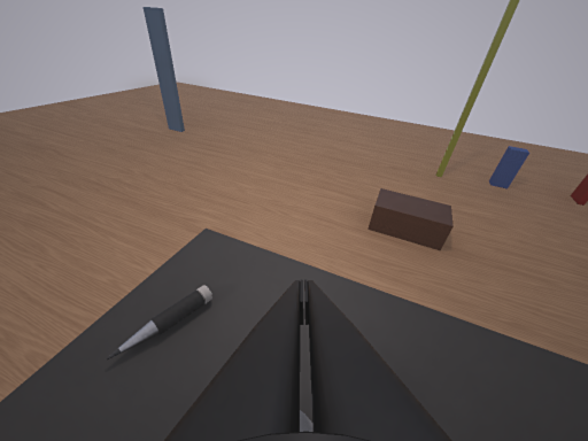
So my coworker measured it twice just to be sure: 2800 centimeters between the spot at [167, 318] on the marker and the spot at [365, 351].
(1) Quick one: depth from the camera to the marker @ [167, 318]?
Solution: ~23.6 centimeters
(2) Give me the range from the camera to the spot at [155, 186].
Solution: ~205.1 centimeters
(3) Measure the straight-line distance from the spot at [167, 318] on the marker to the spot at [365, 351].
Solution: I think there's been a mix-up: it looks like 20.8 centimeters, not 2800 centimeters.
